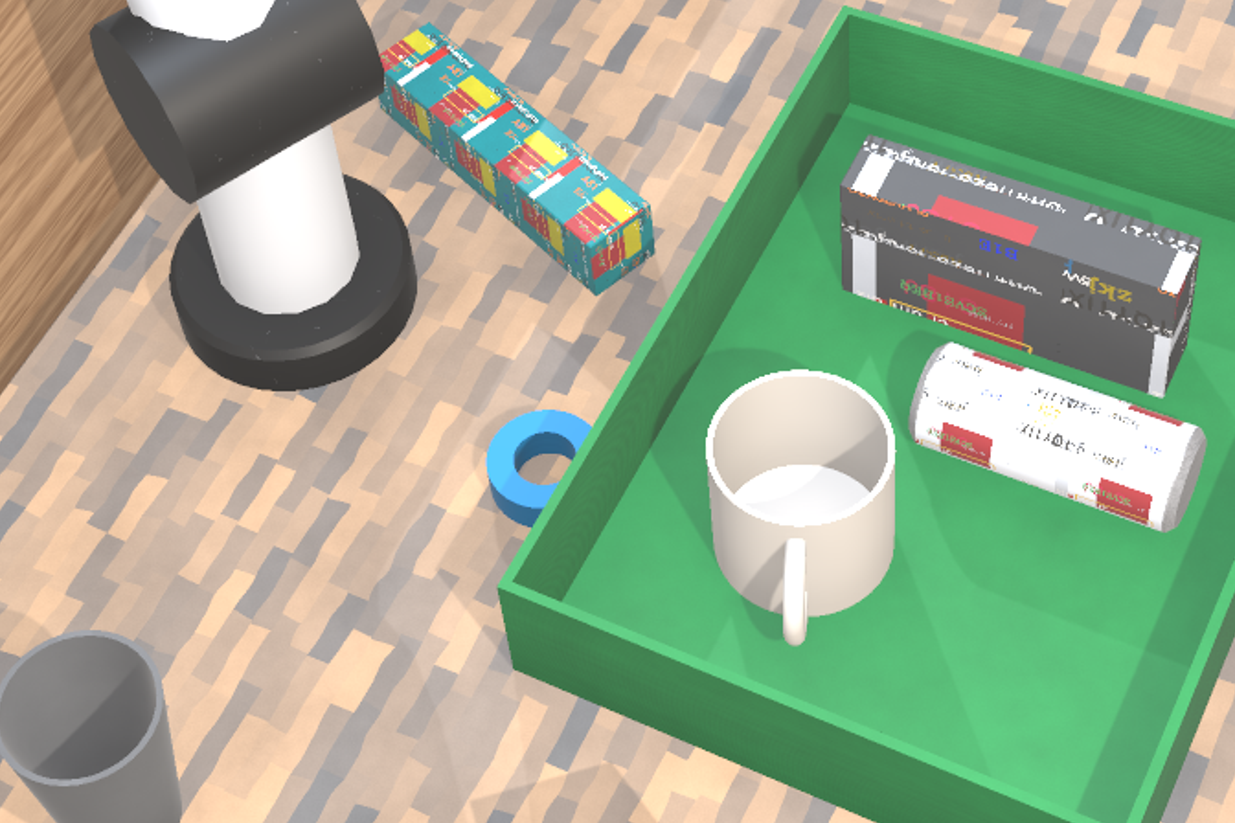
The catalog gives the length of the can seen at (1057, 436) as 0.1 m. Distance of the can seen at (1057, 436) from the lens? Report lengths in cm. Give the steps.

Real size = 10.0 cm (from the question)
Endpoints: (918, 389), (1196, 484)
Apparent size = √((1196 - 918)² + (484 - 389)²) = 294 px
Focal length ≈ 2660 px
Depth = focal length · real size / apparent size = 2660 · 10.0 / 294 = 90.5 cm
